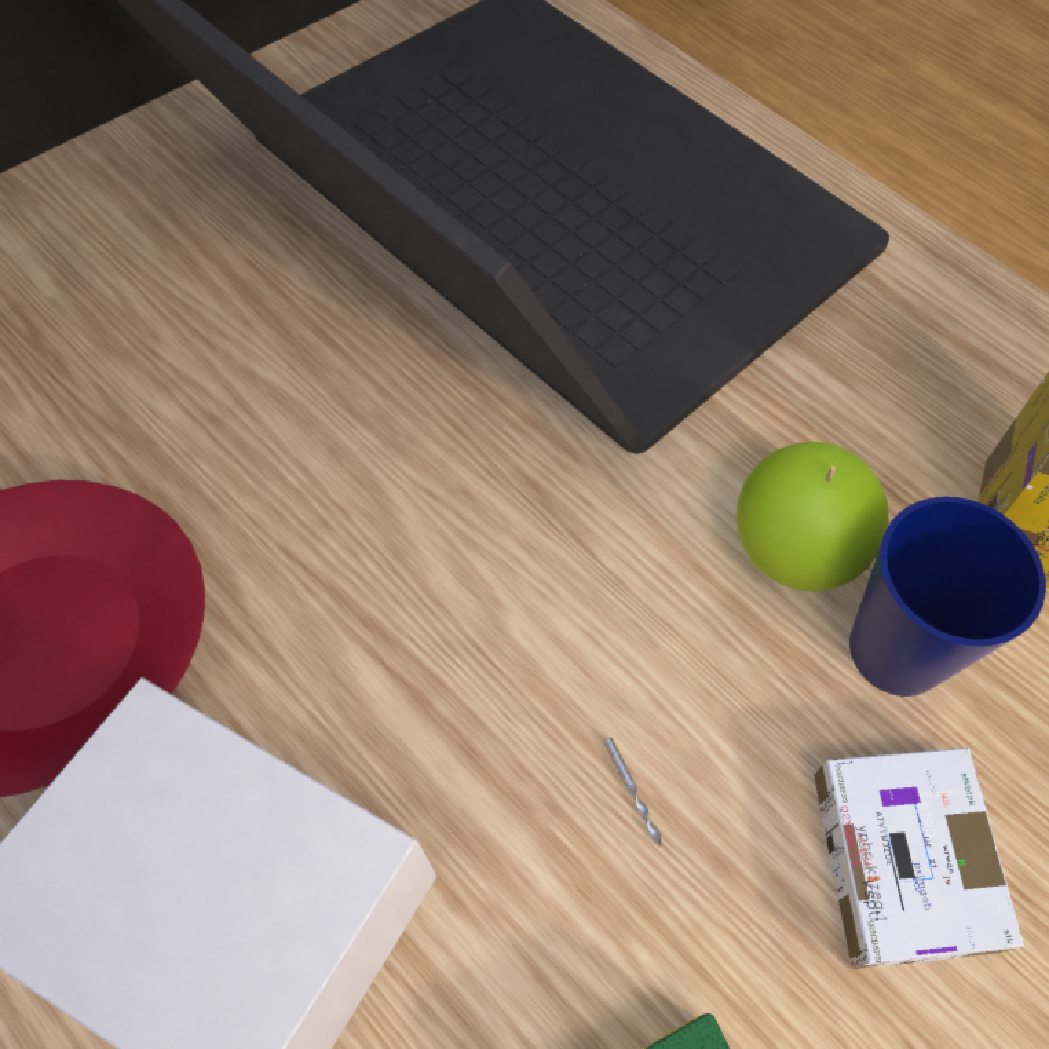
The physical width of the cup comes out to 0.097 metres.
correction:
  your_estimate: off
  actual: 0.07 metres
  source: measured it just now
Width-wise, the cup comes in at 0.07 metres.
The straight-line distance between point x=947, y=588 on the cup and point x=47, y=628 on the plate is 0.317 metres.
